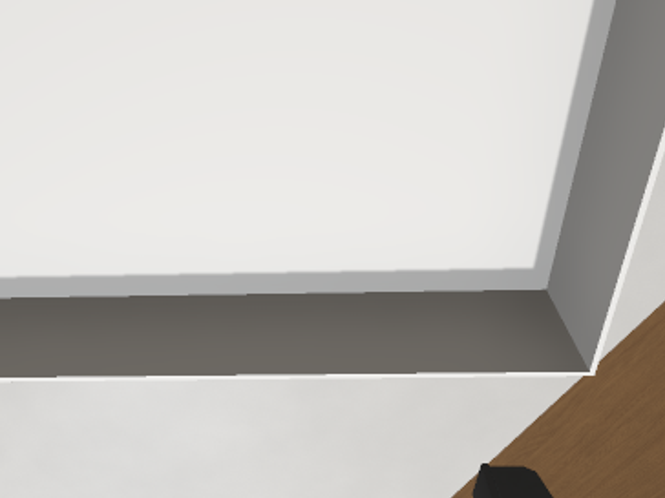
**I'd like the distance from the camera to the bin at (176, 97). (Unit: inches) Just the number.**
10.4

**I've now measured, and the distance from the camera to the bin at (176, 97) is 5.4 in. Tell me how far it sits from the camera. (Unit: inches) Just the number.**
5.4

